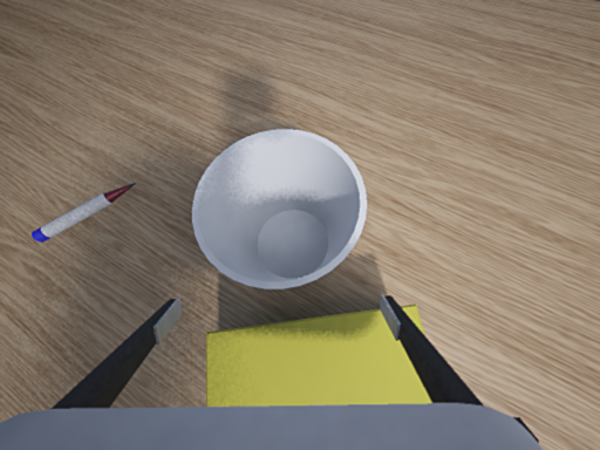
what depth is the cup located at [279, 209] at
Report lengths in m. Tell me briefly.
Estimated at 0.2 metres.
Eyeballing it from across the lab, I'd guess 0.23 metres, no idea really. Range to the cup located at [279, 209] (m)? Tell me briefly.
Close to 0.2 metres.
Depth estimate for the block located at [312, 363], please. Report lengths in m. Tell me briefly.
Approximately 0.13 metres.
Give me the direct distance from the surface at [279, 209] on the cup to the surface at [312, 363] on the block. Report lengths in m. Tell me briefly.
roughly 0.11 metres
